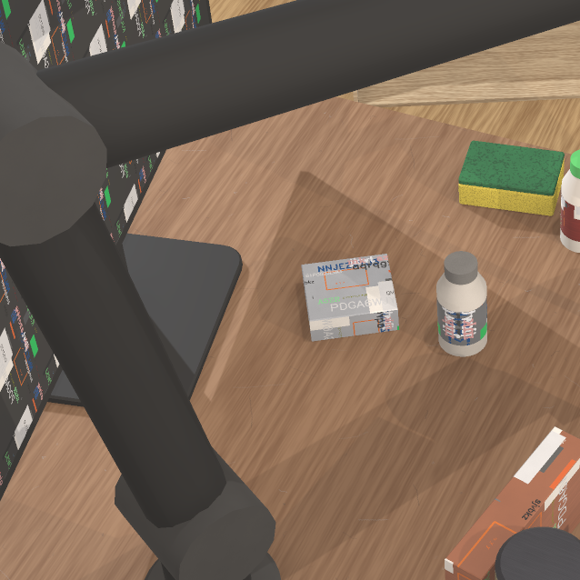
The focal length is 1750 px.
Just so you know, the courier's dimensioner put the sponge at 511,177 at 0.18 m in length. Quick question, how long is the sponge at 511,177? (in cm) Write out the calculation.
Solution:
Physical size ≈ 18.0 cm (as stated)
There's nothing to calculate: the length is 18.0 cm.
